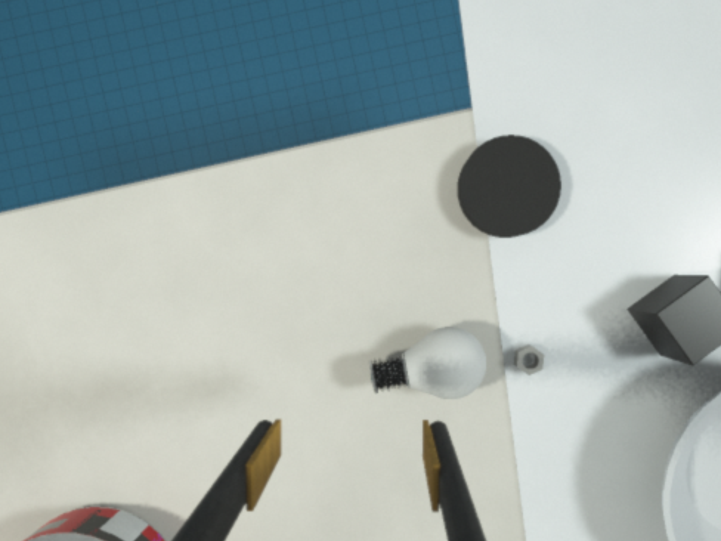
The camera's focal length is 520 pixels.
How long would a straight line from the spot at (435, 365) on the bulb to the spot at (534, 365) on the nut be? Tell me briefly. approx 59mm
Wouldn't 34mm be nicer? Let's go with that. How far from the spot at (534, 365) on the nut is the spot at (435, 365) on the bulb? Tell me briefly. Roughly 59mm.
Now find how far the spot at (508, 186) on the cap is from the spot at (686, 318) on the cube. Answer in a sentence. It's about 99mm.
